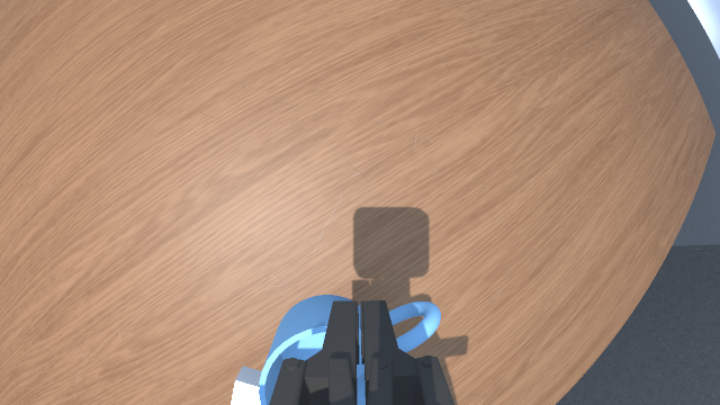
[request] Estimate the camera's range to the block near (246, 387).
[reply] 0.183 m.
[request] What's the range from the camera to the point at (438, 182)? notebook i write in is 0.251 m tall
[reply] 0.245 m.
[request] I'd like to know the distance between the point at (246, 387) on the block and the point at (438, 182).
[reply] 0.207 m.
